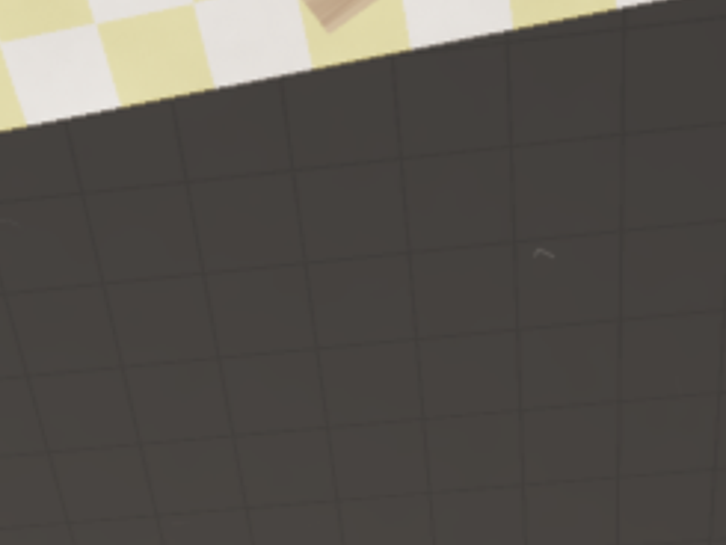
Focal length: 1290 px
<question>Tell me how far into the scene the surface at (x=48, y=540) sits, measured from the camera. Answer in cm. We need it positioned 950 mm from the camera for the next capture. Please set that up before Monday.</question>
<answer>About 54.7 cm</answer>
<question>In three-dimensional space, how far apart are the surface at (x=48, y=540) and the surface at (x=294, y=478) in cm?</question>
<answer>About 11.3 cm</answer>
